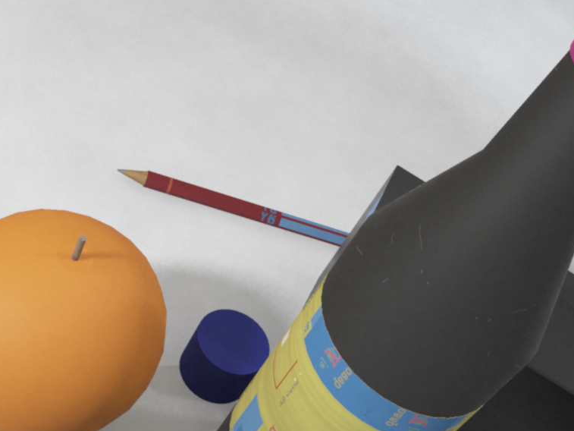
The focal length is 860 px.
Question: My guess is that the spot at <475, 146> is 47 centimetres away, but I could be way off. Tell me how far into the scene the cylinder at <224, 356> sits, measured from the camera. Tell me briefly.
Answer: 34.2 centimetres or so.

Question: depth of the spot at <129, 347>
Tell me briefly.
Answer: 27.8 centimetres from the camera.

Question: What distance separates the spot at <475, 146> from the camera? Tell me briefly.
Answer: Somewhere near 57.2 centimetres.

